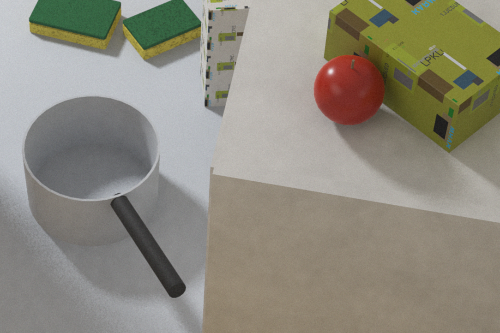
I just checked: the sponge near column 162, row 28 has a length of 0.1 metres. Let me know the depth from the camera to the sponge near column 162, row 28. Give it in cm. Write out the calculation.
True span ≈ 10.0 cm (your figure)
Edge pixels: (129, 41), (194, 14)
Span in pixels = √((194 - 129)² + (41 - 14)²) = 70 px
Focal length ≈ 1650 px
Depth = focal length × true span / span in pixels = 1650 × 10.0 / 70 = 235.7 cm
